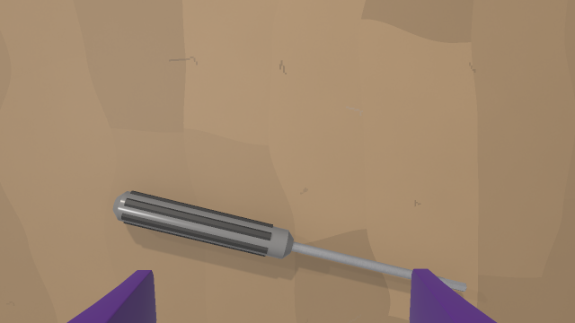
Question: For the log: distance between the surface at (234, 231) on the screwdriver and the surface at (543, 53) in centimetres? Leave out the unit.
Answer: 15

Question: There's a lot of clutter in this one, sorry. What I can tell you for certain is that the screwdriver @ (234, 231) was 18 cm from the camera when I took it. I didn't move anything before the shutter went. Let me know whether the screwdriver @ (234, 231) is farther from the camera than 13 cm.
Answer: yes

